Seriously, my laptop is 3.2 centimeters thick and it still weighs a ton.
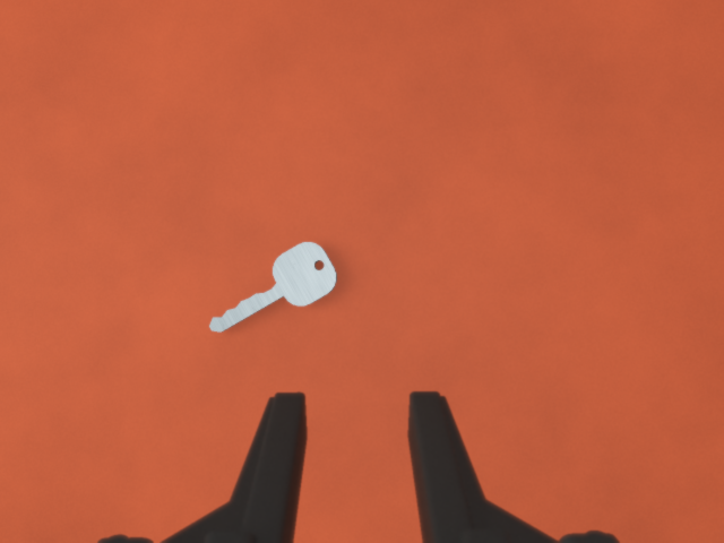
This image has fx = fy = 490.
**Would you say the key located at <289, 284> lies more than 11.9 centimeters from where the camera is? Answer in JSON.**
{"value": true}

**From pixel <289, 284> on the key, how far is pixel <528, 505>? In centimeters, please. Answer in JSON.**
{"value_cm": 12.6}

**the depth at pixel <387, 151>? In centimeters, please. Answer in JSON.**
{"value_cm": 19.8}

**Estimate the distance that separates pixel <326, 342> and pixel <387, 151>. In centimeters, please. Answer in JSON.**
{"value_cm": 8.1}

